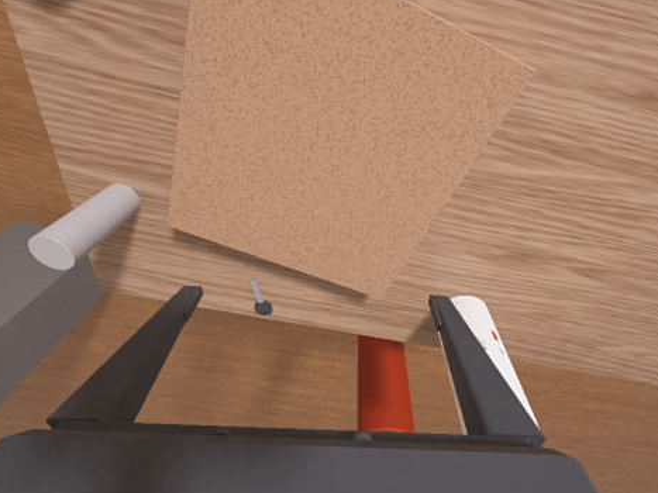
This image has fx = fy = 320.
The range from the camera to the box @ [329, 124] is 8.4 inches.
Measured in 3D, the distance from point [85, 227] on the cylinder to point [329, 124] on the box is 7.3 inches.
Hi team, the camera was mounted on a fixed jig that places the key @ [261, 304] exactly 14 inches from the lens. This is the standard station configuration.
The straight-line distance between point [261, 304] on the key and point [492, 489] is 12.2 inches.
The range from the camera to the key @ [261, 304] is 14 inches.
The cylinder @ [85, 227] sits 9.5 inches from the camera.
